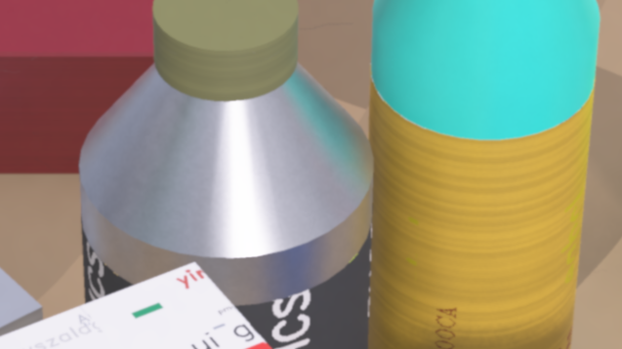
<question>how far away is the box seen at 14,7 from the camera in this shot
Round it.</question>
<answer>~0.8 metres</answer>
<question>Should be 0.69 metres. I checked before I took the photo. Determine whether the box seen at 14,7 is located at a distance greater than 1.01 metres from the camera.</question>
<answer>no</answer>
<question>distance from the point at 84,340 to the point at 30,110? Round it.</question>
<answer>~0.24 metres</answer>
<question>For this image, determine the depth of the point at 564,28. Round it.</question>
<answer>~0.57 metres</answer>
